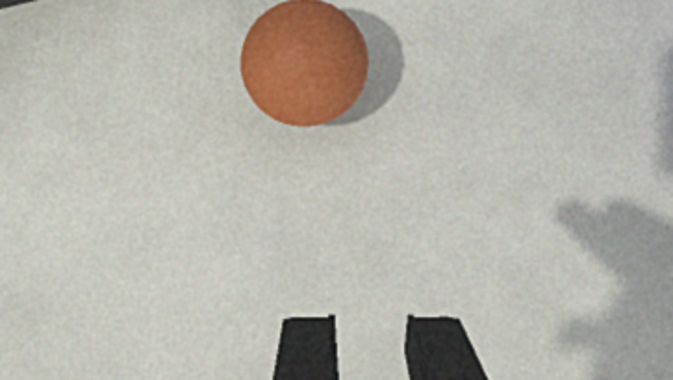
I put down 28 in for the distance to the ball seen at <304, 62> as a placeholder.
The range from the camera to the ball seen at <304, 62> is 8.4 in.
